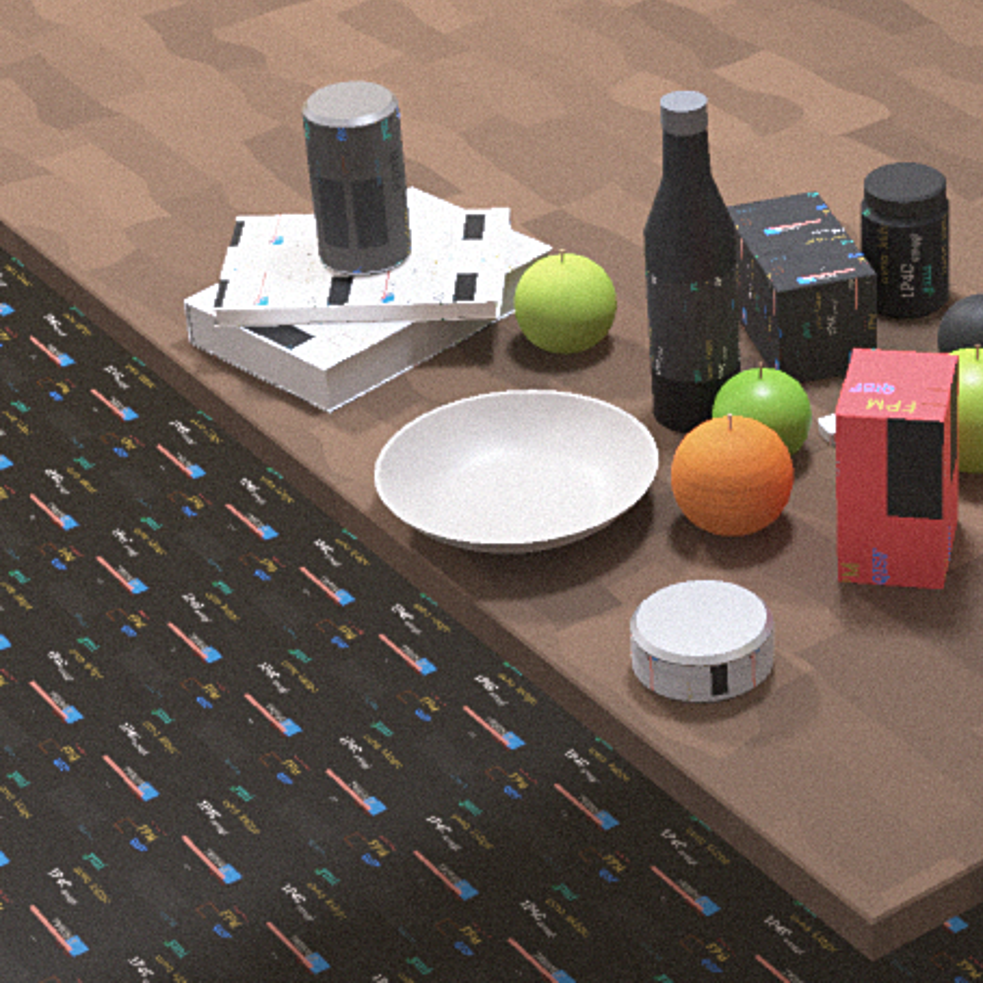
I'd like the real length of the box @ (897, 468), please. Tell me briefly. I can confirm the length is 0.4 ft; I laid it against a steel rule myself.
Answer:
Using the given value, 0.4 ft.
